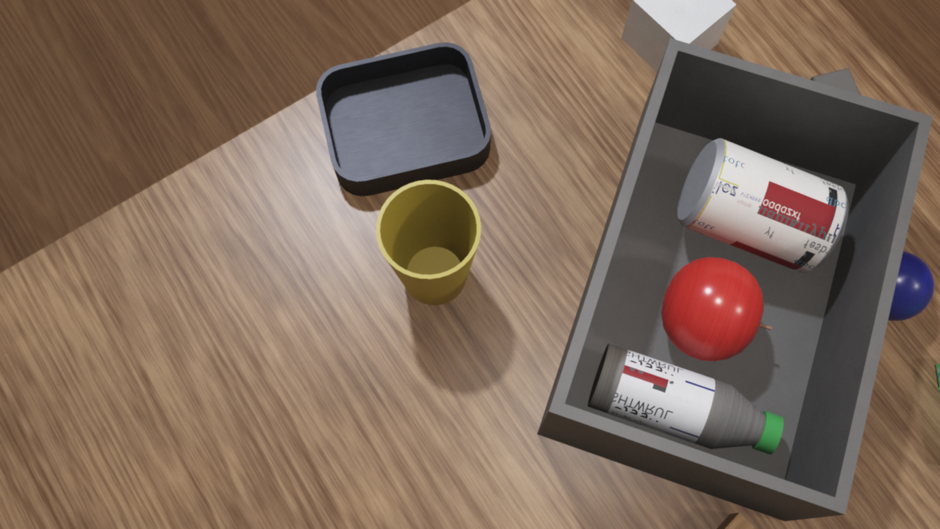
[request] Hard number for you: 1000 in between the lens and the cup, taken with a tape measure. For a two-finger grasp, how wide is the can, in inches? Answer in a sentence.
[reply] I'd put it at 2.8 in.
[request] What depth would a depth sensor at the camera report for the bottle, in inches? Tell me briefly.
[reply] 26.6 in or so.
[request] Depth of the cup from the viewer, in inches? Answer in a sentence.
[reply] It looks closer to 29.6 in, so I'd double-check that 1000 in.
